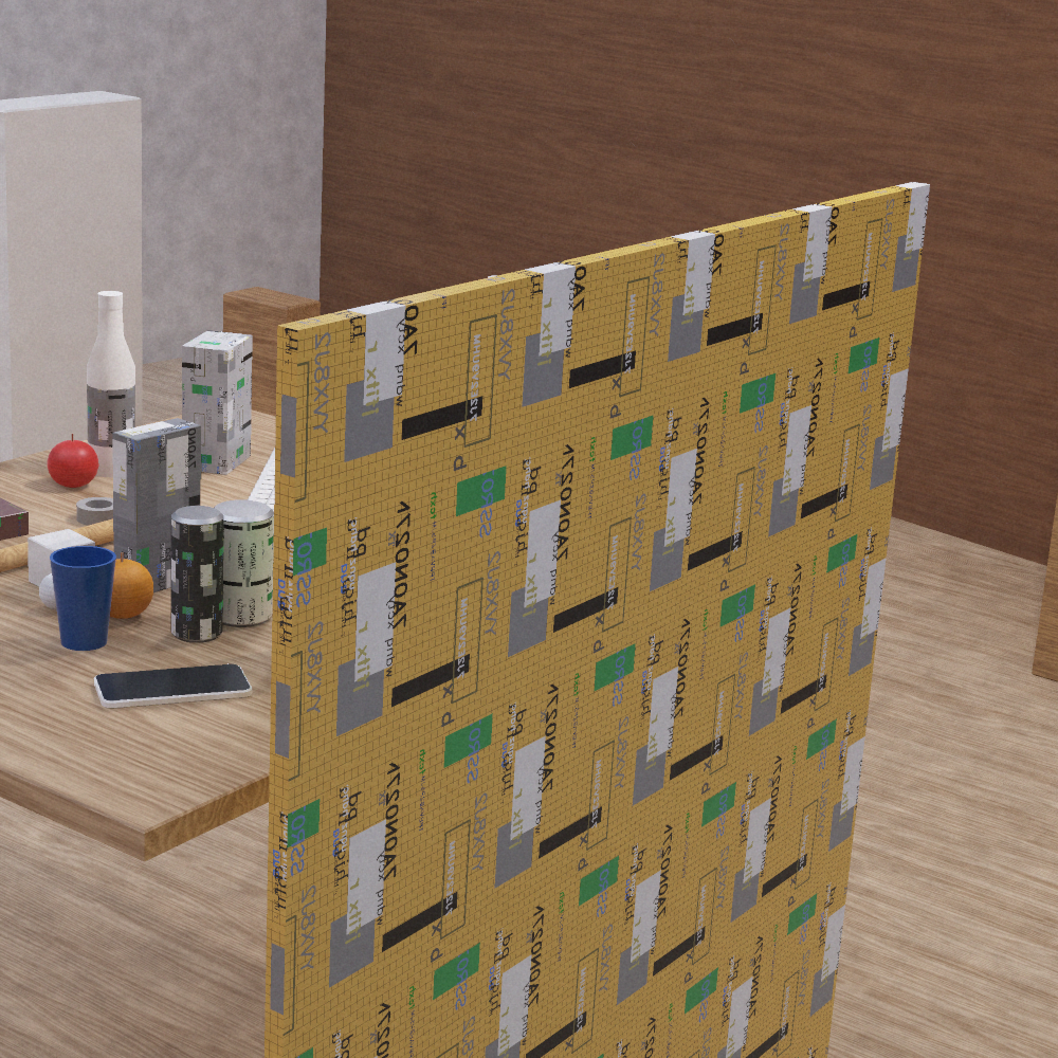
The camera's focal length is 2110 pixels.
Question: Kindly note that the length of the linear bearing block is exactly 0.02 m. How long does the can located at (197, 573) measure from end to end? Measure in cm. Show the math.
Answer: Distance from the camera ≈ 215.4 cm
Edges: (197, 506), (197, 642)
Size in the image = 642 − 506 = 136 px
Physical size = distance from the camera × size in the image ÷ focal length = 215.4 × 136 ÷ 2110 = 13.9 cm
